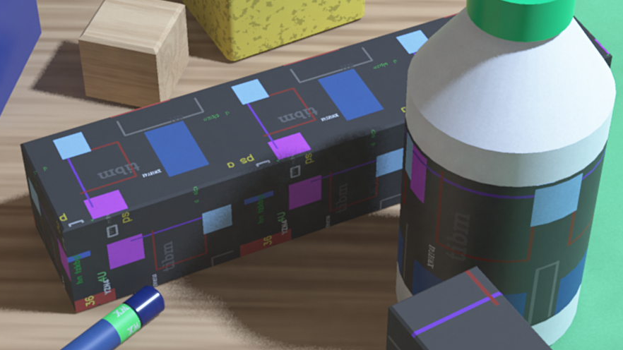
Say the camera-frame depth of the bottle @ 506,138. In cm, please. Estimated at 41.9 cm.
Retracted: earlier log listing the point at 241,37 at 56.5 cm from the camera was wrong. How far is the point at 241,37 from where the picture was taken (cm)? I'd say 58.1 cm.
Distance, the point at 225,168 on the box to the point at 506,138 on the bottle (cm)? Around 10.8 cm, point to point.
